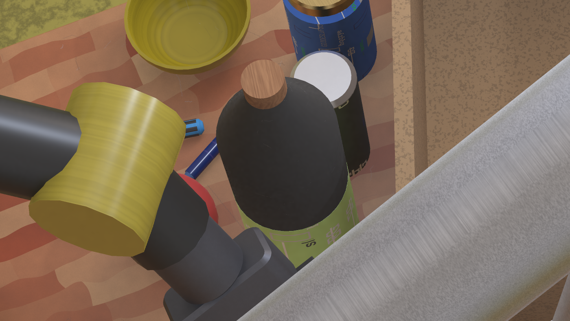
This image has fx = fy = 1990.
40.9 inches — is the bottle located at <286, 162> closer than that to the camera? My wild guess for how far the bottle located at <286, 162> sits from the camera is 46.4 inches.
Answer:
no
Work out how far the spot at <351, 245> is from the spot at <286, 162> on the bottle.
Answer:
approx. 17.6 inches
